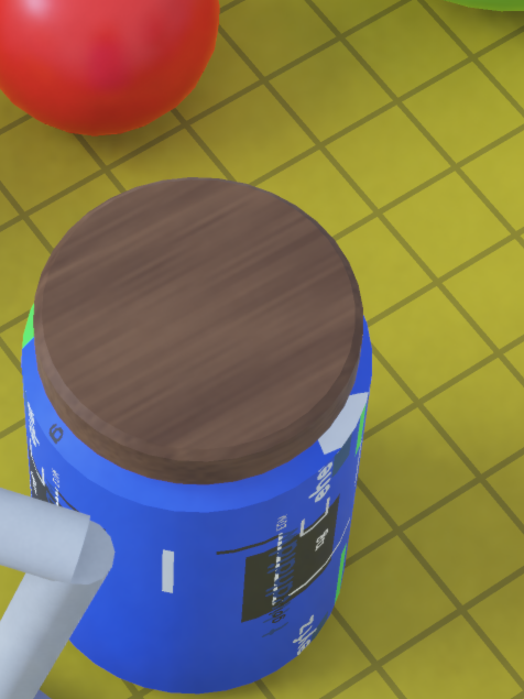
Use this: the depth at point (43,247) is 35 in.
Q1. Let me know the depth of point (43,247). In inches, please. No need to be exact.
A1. 35 in

